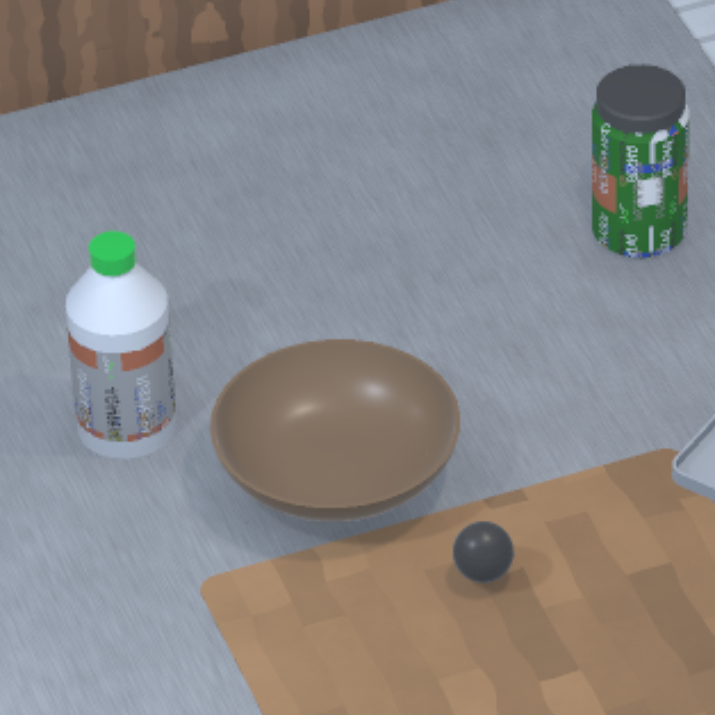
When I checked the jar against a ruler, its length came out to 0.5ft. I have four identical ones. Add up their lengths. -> Going by the figure you gave, it's 2ft.
